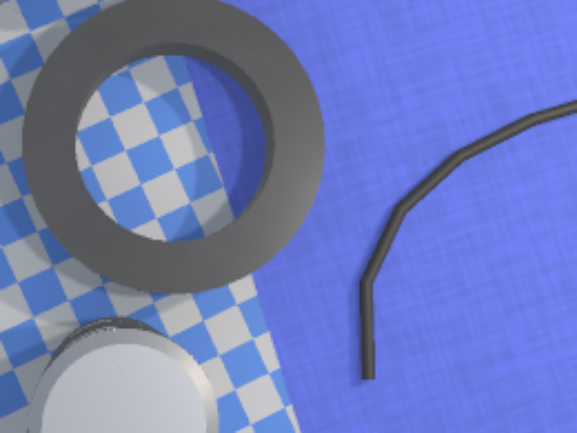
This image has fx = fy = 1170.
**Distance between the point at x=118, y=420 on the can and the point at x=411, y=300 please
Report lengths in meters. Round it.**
The 3D distance between the point at x=118, y=420 on the can and the point at x=411, y=300 comes to 0.18m.

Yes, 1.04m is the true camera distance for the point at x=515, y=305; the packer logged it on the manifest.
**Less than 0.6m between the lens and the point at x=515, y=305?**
No.

